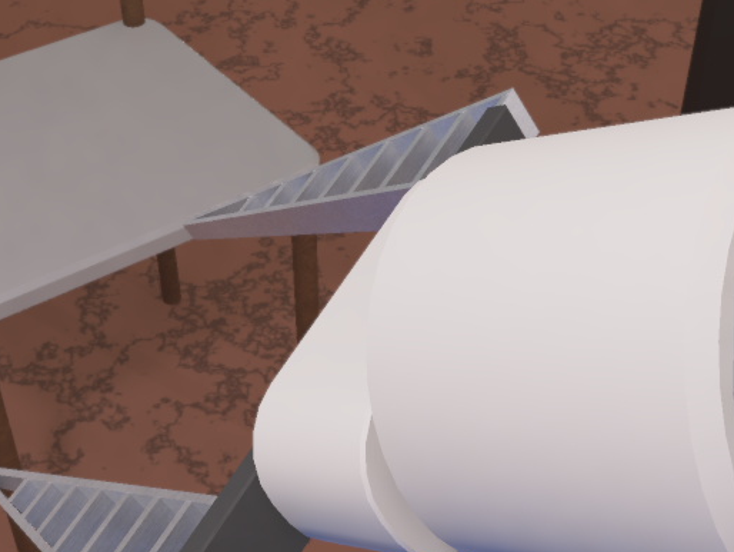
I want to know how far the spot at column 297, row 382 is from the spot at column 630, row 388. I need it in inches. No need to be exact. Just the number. 3
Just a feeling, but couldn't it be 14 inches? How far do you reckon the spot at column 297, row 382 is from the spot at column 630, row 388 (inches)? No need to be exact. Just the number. 3
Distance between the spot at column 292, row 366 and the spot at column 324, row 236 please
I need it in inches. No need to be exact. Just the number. 67
